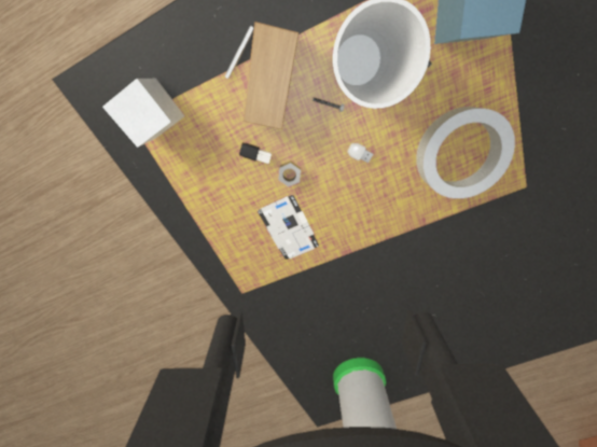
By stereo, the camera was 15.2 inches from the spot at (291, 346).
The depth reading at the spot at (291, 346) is 15.2 inches.
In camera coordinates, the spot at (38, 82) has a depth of 28.9 inches.
